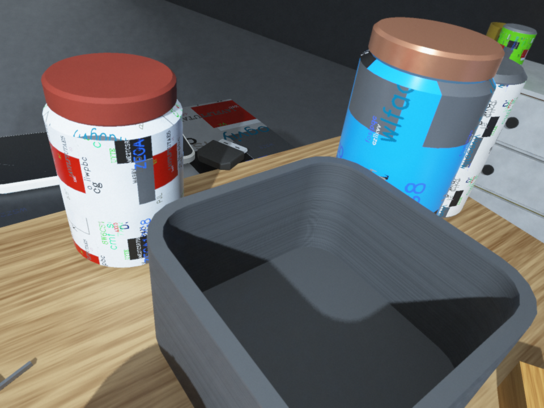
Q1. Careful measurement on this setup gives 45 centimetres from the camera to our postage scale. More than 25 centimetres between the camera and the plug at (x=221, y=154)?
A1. yes

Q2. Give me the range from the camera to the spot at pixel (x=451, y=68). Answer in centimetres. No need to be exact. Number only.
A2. 21

